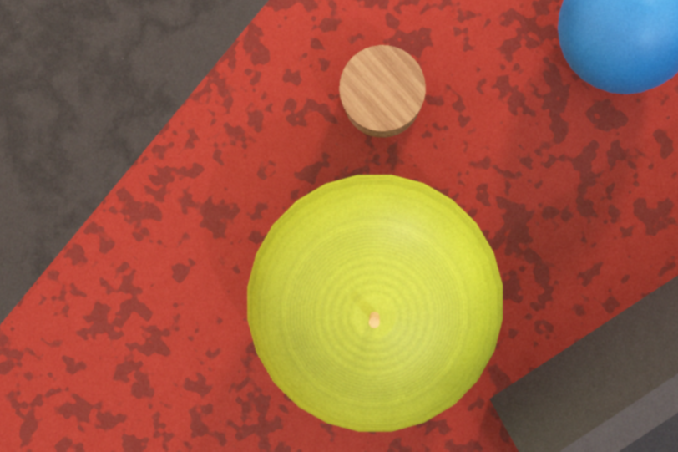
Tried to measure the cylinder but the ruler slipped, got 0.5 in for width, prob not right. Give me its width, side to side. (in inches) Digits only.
1
